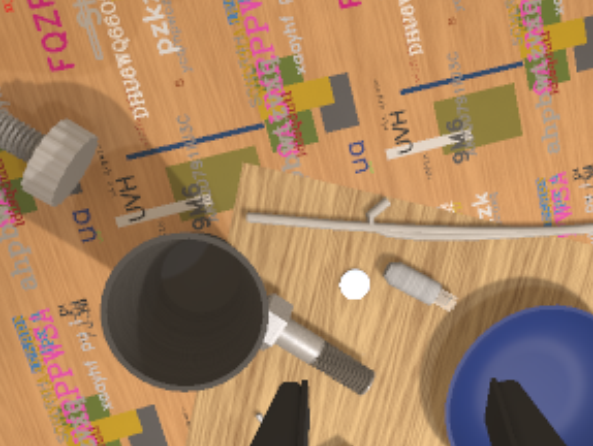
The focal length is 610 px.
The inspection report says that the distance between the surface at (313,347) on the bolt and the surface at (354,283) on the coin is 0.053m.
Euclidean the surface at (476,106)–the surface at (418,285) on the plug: 0.126m
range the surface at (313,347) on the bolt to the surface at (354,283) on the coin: 0.053m
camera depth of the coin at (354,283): 0.409m
